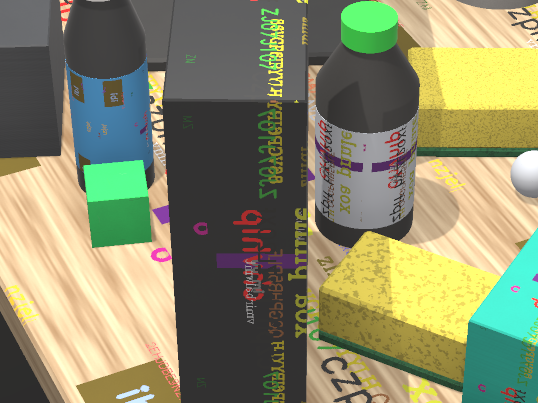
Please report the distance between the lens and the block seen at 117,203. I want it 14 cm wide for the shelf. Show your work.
Actual size ≈ 3.3 cm
Endpoints: (87, 206), (148, 200)
Size in pixels = √((148 − 87)² + (206 − 200)²) = 61 px
Focal length ≈ 1800 px
Depth = focal length × actual size ÷ size in pixels = 1800 × 3.3 ÷ 61 = 97.4 cm
